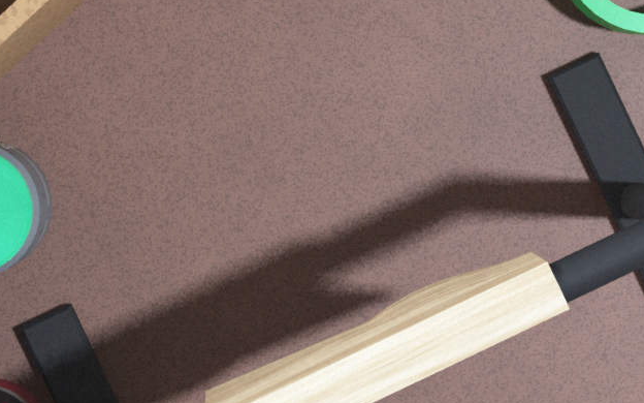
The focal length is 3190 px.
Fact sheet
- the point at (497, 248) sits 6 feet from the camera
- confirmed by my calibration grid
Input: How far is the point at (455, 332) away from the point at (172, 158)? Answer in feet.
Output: 1 foot
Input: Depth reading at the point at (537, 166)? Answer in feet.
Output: That's 6 feet.
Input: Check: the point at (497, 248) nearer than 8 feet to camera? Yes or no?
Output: Yes.
